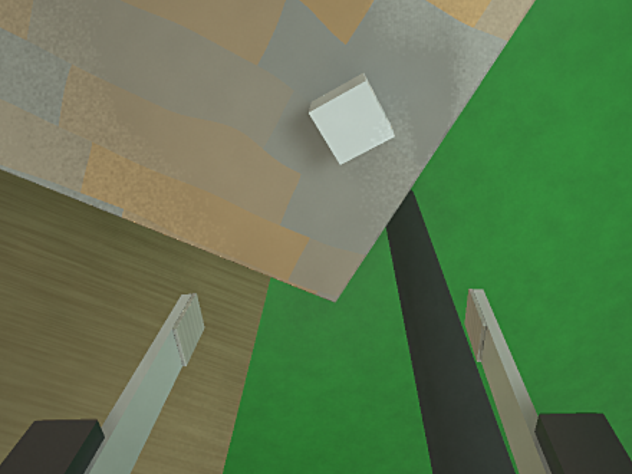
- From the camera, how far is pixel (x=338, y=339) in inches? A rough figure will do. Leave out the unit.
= 52
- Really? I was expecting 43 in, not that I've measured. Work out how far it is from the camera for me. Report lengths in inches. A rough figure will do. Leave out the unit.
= 52
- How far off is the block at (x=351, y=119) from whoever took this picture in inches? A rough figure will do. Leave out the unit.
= 7
